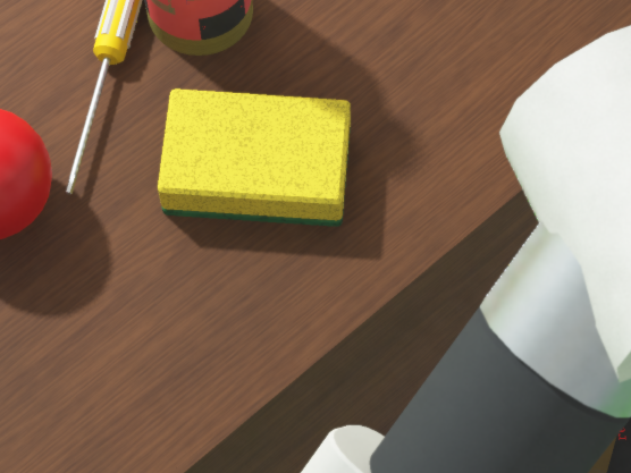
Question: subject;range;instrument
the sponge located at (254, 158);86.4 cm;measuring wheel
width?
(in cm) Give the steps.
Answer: Distance = 86.4 cm (given)
Edge pixels: (249, 220), (258, 95)
Apparent size = sqrt((258 - 249)**2 + (220 - 95)**2) = 125 px
Focal length ~ 1720 px
True size = distance * apparent size / focal length = 86.4 * 125 / 1720 = 6.3 cm
